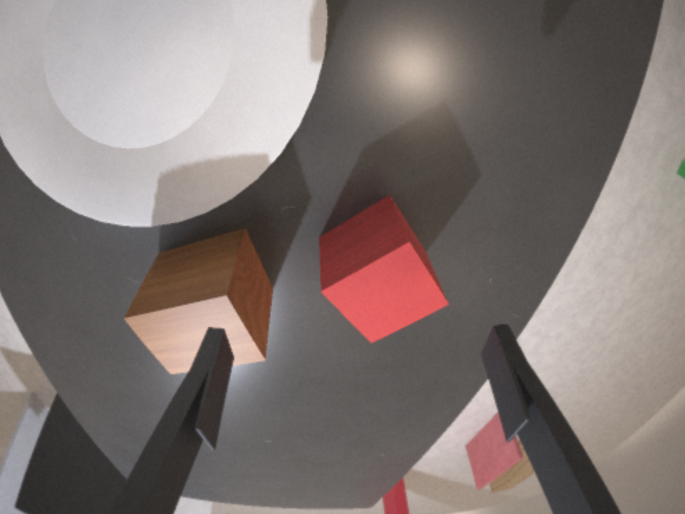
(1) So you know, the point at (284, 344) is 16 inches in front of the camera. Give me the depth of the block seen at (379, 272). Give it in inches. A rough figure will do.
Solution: 10 inches
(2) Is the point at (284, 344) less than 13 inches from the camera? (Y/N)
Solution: N
